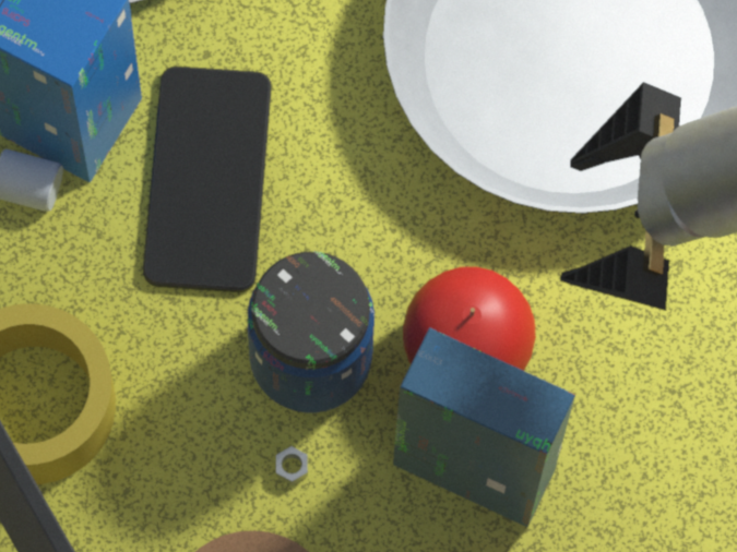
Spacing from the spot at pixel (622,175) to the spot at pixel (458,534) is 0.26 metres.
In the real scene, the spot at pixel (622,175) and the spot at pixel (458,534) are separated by 0.26 metres, point to point.
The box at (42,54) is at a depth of 1.99 metres.
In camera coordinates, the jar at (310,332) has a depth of 2.01 metres.
